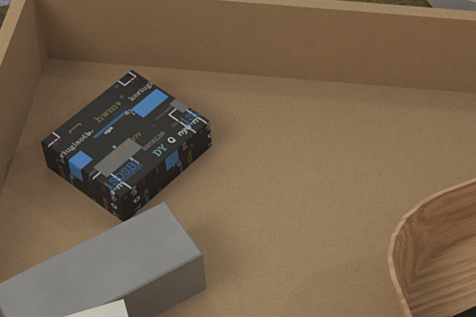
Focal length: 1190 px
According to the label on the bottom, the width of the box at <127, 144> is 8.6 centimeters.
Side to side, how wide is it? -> 8.6 centimeters
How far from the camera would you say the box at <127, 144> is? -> 76.2 centimeters
